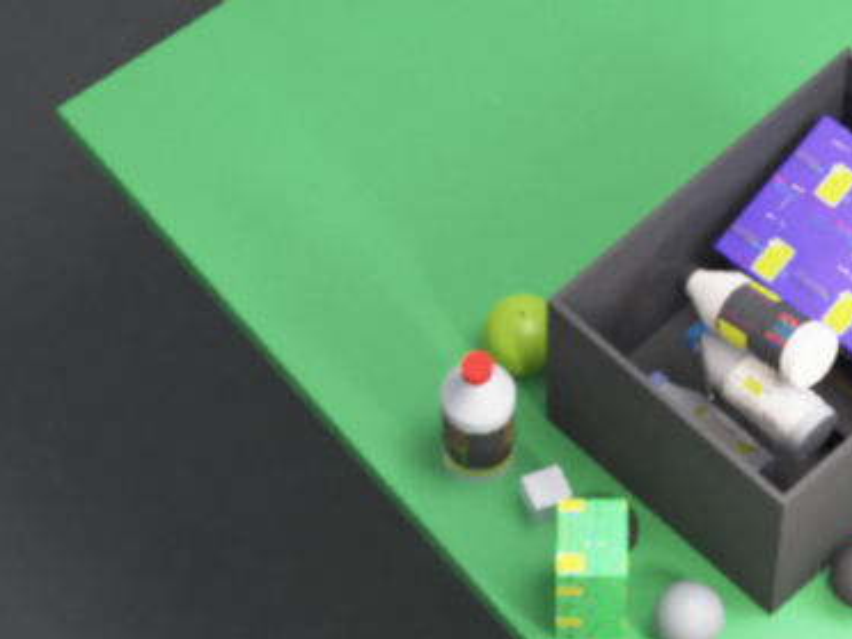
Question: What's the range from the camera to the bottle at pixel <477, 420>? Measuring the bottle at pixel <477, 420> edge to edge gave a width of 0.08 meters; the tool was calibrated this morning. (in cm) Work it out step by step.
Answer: Actual span = 8.0 cm, as given
Opposite edges: (443, 416), (514, 416)
Apparent span = 514 - 443 = 71 px
Focal length ≈ 4080 px
Depth = focal length × actual span / apparent span = 4080 × 8.0 / 71 = 459.7 cm
